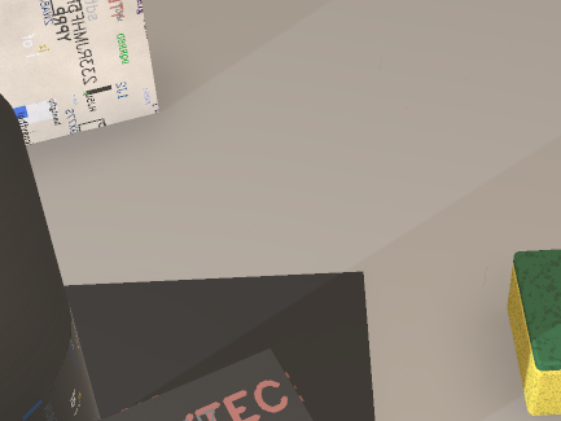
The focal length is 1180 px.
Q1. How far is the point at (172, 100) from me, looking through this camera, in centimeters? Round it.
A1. roughly 69 cm

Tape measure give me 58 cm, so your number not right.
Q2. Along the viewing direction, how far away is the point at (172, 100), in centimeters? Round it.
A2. 58 cm

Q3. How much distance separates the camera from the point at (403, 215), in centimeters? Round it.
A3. roughly 52 cm

